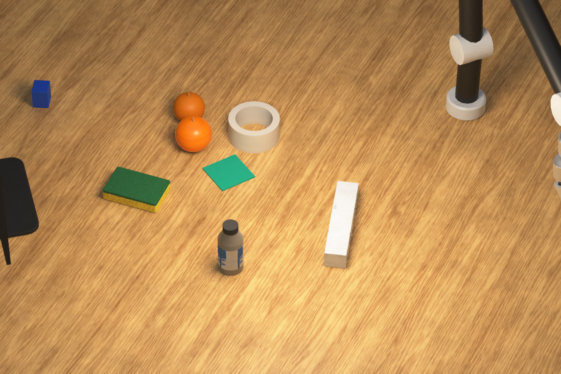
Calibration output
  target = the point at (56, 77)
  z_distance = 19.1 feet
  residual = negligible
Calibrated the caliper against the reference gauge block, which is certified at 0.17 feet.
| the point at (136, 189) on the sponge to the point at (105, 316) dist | 1.4 feet |
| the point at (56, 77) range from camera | 19.1 feet |
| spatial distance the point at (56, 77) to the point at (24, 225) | 2 feet |
